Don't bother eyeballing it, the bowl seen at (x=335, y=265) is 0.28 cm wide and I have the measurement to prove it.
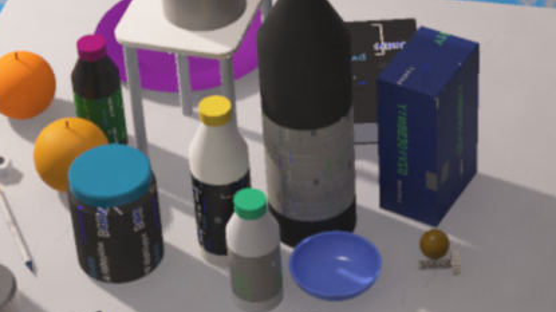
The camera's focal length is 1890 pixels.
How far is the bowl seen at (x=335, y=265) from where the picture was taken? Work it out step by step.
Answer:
0.28 cm can't be right, so I'll go by the picture.
Real size ≈ 8.8 cm
Edges: (290, 266), (381, 266)
Size in pixels = 381 - 290 = 91 px
Distance = focal length × real size / size in pixels = 1890 × 8.8 / 91 = 182.8 cm
